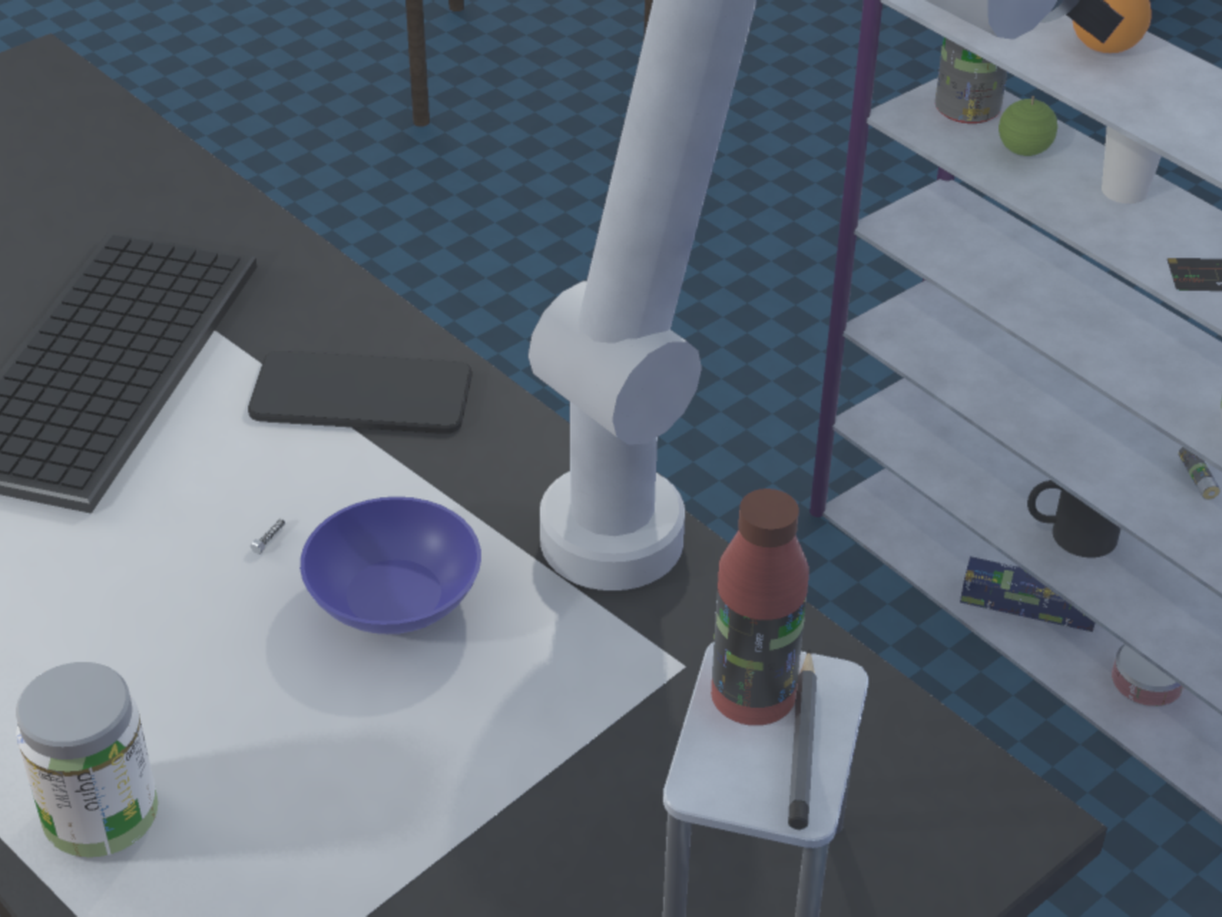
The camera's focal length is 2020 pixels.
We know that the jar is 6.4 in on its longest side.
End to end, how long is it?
6.4 in
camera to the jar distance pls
approx. 62.6 in
